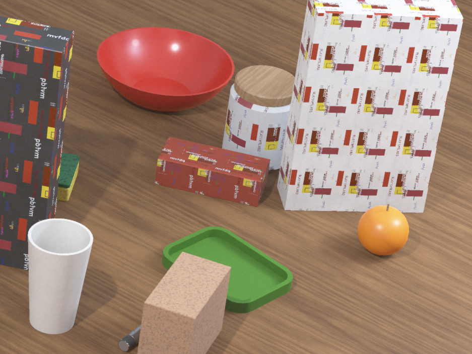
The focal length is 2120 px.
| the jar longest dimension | 0.12 meters. |
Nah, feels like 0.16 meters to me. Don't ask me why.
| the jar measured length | 0.12 meters. |
